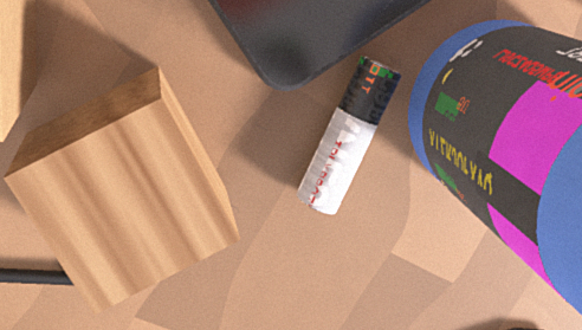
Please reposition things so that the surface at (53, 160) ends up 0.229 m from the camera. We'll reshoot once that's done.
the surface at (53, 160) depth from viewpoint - 0.214 m
